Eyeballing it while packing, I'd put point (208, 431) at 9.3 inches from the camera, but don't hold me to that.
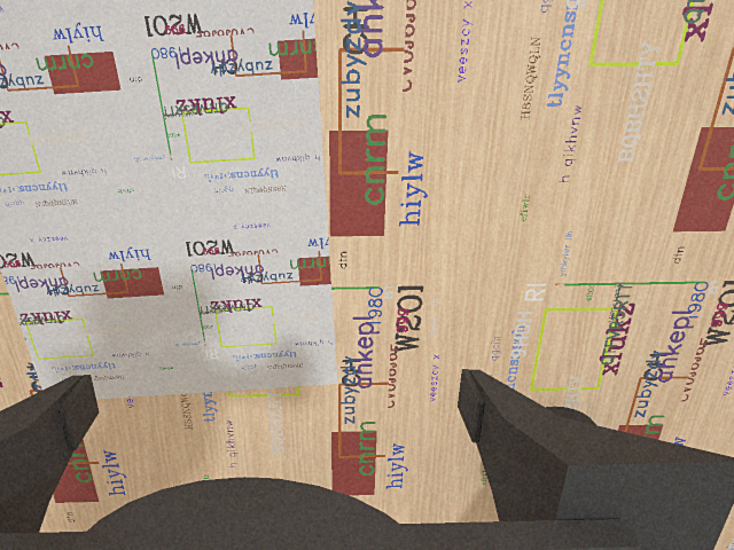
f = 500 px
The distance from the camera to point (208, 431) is 14.4 inches.
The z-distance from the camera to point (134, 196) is 11.5 inches.
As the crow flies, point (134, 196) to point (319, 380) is 6.9 inches.
